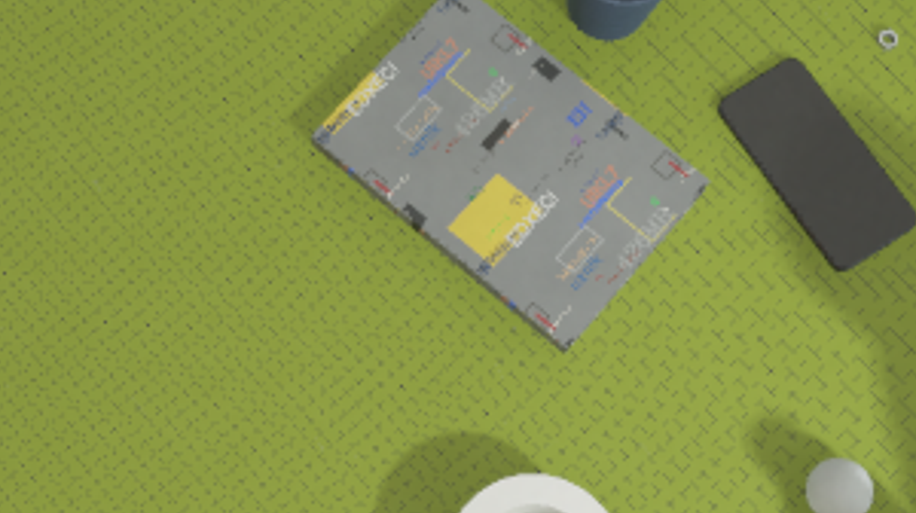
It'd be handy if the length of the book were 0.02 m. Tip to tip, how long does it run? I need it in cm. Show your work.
Distance ~ 131.9 cm
Edges: (384, 58), (636, 267)
Size in the image = sqrt((636 - 384)**2 + (267 - 58)**2) = 327 px
Focal length ~ 1890 px
Physical size = distance * size in the image / focal length = 131.9 * 327 / 1890 = 22.8 cm
